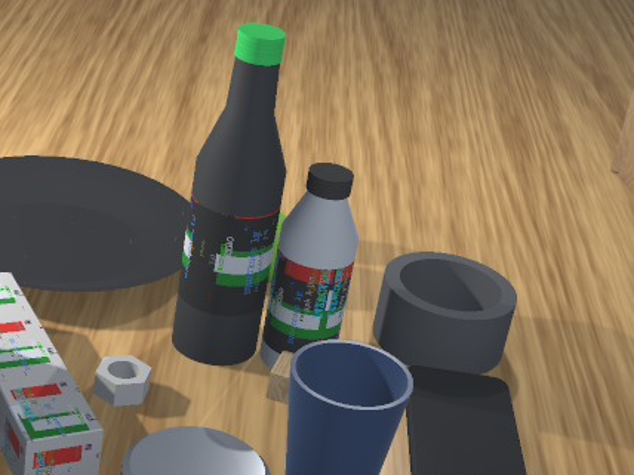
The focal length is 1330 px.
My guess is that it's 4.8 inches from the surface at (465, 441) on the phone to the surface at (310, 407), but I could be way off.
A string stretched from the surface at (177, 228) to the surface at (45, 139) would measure 8.4 inches.
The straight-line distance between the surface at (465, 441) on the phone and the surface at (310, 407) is 6.5 inches.
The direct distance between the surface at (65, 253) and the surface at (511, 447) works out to 14.5 inches.
